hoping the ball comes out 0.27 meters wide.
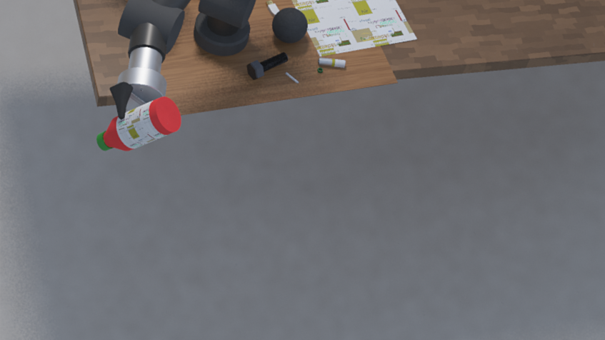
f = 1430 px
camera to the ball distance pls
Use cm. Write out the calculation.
Real size ≈ 6.6 cm
Edge pixels: (272, 25), (307, 25)
Size in pixels = 307 - 272 = 35 px
Distance = focal length * real size / size in pixels = 1430 * 6.6 / 35 = 269.7 cm
